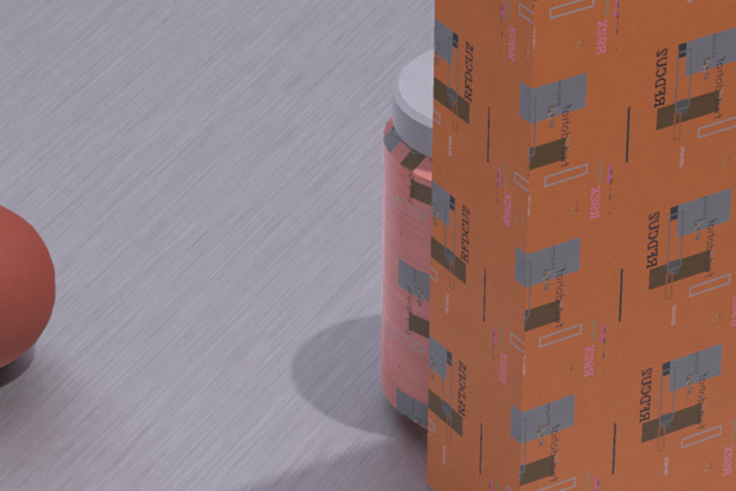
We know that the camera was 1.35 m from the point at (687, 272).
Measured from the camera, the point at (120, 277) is 1.56 m away.
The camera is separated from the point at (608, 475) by 1.37 m.
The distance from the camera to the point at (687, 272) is 1.35 m.
